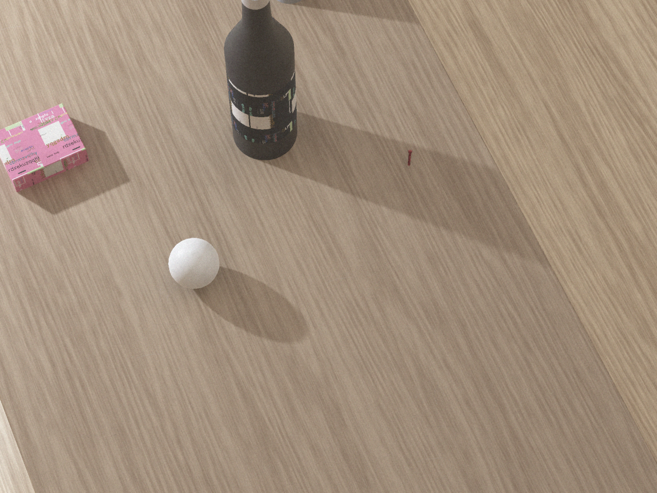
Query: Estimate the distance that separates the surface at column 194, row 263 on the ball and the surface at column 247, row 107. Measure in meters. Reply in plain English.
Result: It comes to 0.2 metres.
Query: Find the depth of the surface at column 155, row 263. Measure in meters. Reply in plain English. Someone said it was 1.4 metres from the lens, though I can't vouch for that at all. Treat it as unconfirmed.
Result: 2 metres or so.
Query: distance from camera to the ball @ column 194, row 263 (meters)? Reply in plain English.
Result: That's 1.9 metres.
